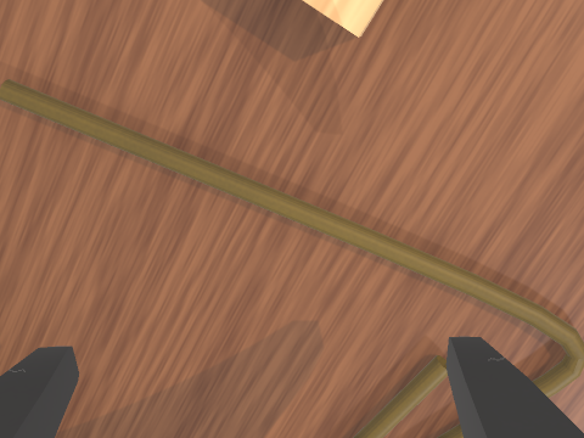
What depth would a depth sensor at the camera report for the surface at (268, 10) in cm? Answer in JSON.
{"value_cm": 12.6}
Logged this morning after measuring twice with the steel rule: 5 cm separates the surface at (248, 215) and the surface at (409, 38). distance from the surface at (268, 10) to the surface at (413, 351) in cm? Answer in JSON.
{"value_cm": 8}
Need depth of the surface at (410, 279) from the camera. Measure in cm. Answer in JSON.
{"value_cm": 13.7}
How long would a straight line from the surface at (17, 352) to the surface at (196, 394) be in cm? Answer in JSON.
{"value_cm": 4.5}
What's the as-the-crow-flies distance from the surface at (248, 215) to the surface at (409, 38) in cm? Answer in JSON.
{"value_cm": 5}
